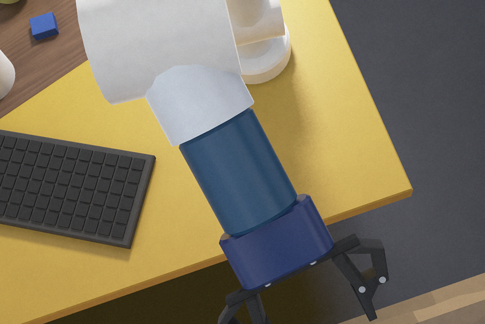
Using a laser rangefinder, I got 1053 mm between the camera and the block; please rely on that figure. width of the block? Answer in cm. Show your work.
Depth = 105.3 cm (from the question)
Edges: (31, 30), (56, 22)
Span in pixels = √((56 − 31)² + (30 − 22)²) = 26 px
Focal length ≈ 710 px
True span = depth × span in pixels ÷ focal length = 105.3 × 26 ÷ 710 = 3.9 cm
